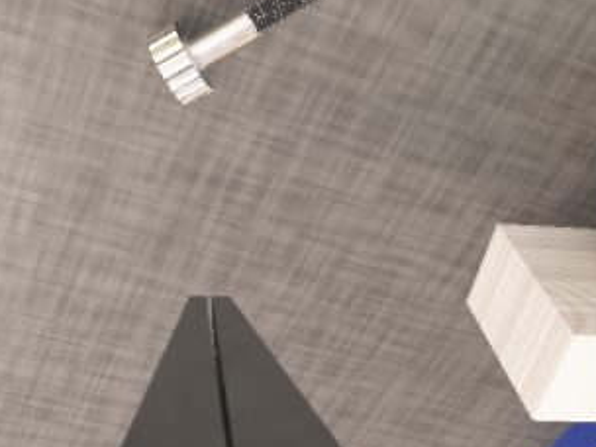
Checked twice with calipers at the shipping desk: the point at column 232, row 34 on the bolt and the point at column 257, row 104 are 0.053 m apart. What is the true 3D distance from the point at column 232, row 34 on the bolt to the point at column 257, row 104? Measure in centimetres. 5.3 centimetres
